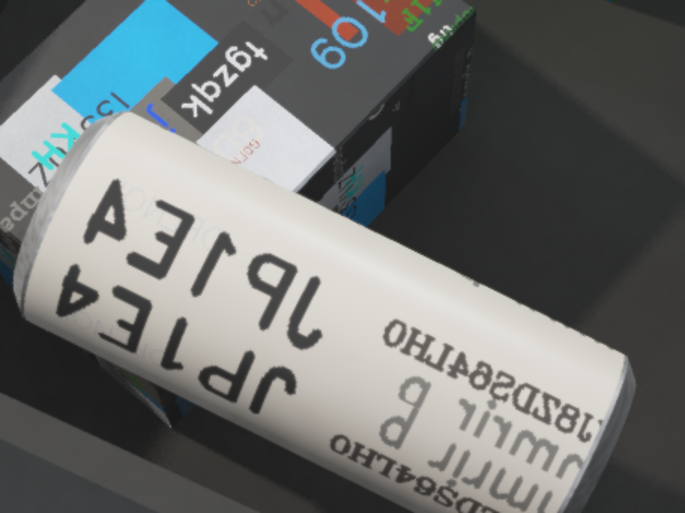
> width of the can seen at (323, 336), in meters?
0.051
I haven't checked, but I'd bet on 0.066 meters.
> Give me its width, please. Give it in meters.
0.051
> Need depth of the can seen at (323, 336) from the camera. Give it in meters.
0.36
